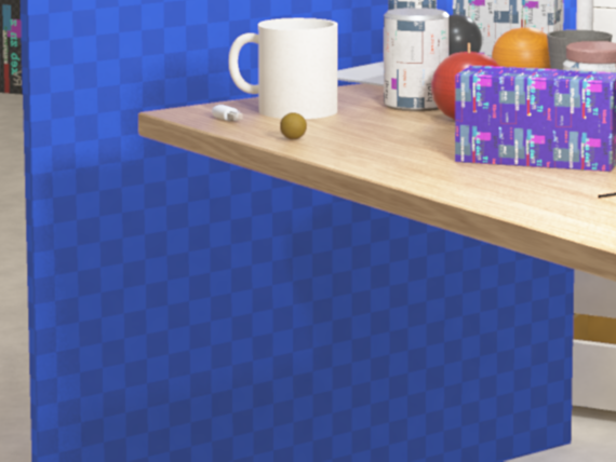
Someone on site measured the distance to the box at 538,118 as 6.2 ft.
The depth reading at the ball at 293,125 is 6.6 ft.
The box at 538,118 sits 6.2 ft from the camera.
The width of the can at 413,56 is 0.2 ft.
